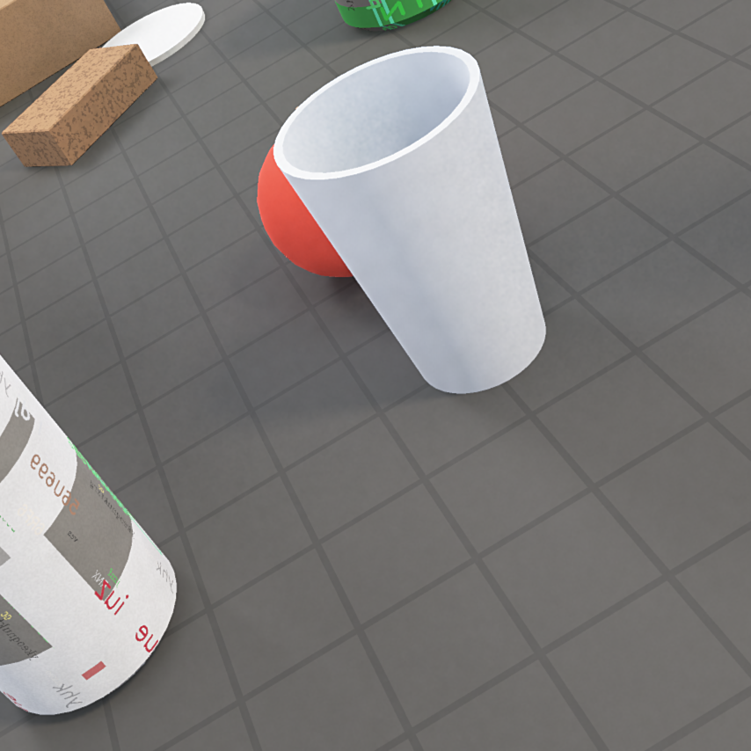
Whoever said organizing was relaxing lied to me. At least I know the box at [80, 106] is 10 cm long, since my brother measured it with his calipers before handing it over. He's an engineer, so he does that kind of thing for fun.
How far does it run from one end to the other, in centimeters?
10

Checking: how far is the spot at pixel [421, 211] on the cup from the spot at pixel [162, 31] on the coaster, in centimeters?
49.1

